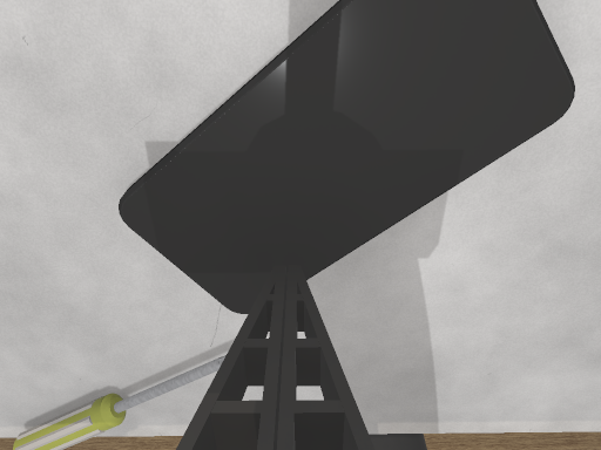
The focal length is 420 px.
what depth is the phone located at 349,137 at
Approx. 138 mm
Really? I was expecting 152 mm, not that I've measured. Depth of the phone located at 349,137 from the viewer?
Approx. 138 mm
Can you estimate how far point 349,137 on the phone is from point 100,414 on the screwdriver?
Approx. 179 mm
